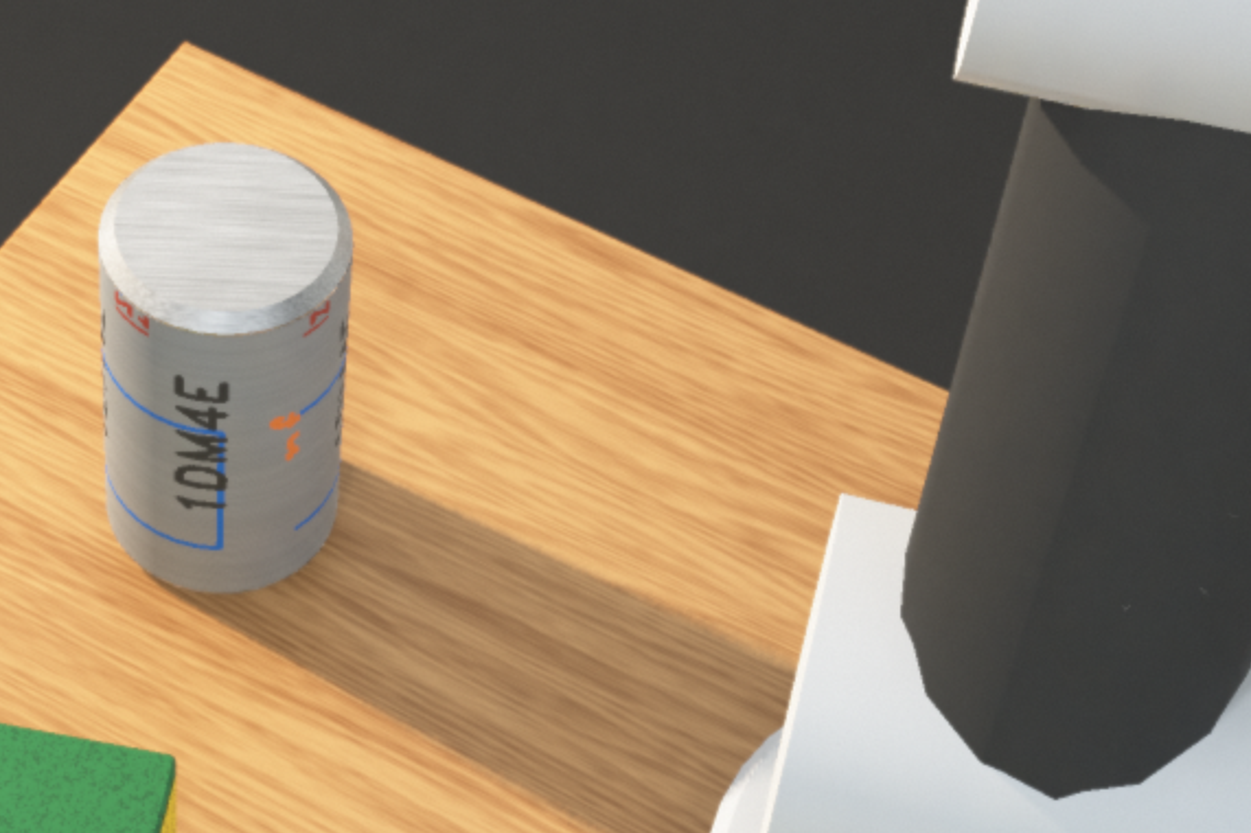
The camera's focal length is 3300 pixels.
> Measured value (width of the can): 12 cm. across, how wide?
It's 12 cm.
